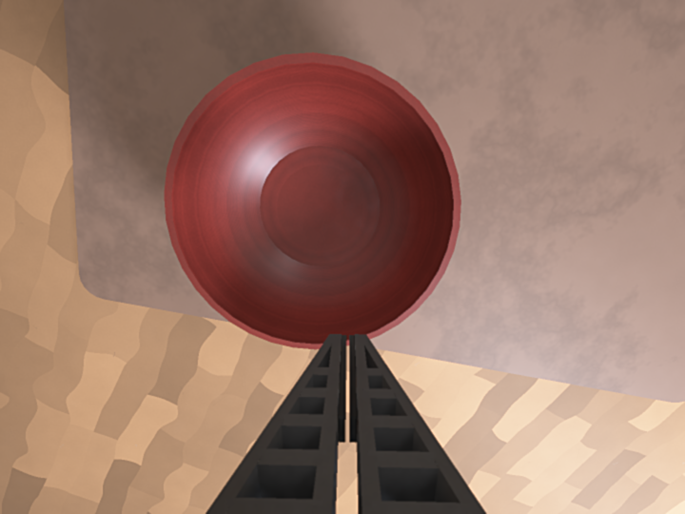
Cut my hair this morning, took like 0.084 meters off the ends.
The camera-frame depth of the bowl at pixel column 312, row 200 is 0.156 meters.
